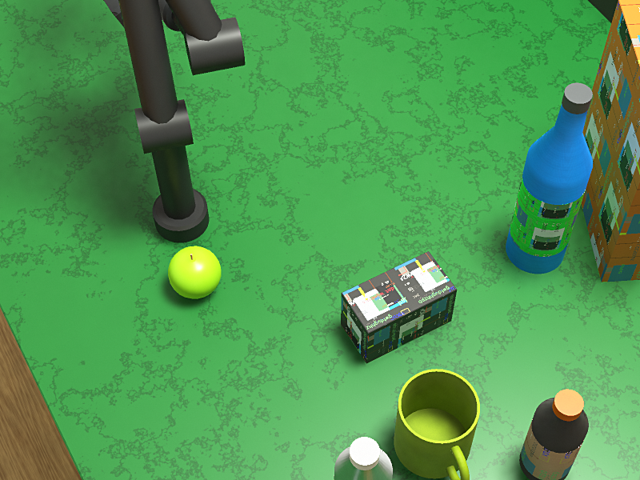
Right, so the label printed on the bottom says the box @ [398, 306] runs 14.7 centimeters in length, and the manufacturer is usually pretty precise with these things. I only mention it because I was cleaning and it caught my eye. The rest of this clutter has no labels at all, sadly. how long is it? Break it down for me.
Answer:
Real span = 14.7 cm (your figure)
Answer: 14.7 cm
